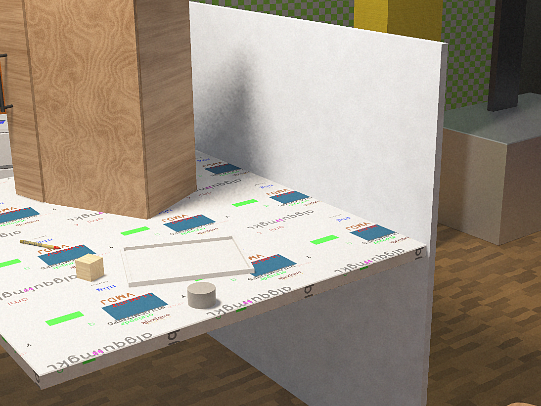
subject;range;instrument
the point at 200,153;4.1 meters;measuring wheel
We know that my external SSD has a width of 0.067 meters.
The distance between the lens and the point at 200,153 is 4.1 meters.
